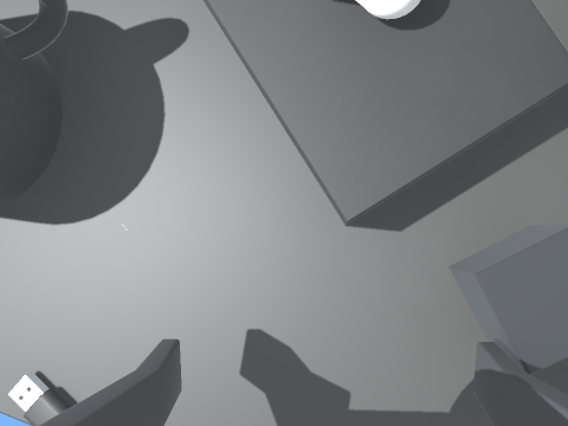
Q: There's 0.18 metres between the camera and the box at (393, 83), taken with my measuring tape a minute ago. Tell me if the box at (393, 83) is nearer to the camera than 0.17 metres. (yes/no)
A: No.
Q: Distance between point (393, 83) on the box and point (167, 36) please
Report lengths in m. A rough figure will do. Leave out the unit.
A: 0.13
